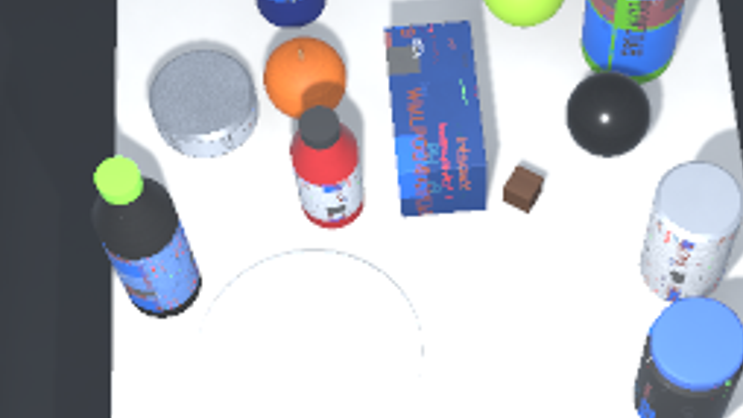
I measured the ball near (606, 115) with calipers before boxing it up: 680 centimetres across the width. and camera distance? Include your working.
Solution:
680 centimetres can't be right, so I'll go by the picture.
True size ≈ 6.4 cm
Endpoints: (577, 144), (635, 86)
Size in pixels = √((635 − 577)² + (144 − 86)²) = 82 px
Focal length ≈ 1630 px
Distance from the camera = focal length × true size ÷ size in pixels = 1630 × 6.4 ÷ 82 = 127.2 cm
